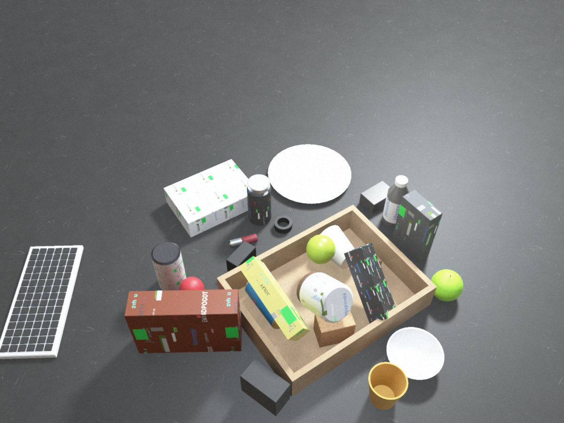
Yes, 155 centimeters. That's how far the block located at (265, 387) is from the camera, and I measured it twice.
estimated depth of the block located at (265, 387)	155 centimeters
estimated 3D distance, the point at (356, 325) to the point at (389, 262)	26 centimeters
